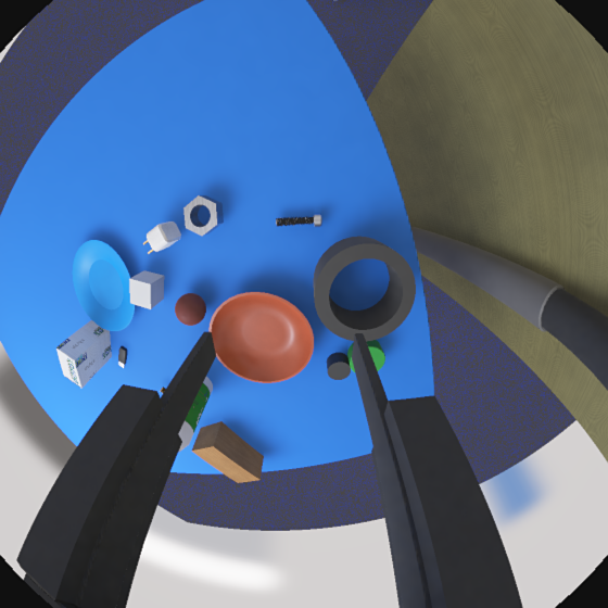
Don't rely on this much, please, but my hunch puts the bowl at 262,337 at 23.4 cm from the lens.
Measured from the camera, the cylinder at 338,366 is 30.3 cm away.
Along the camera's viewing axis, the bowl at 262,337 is 30.8 cm out.
